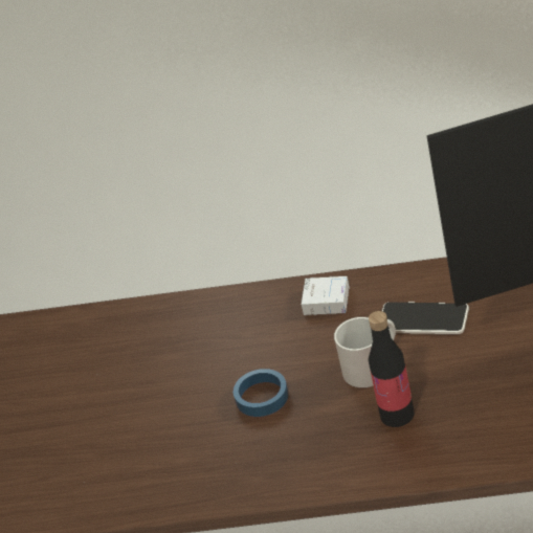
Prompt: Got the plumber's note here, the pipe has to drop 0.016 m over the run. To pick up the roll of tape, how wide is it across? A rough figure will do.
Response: approximately 0.1 m

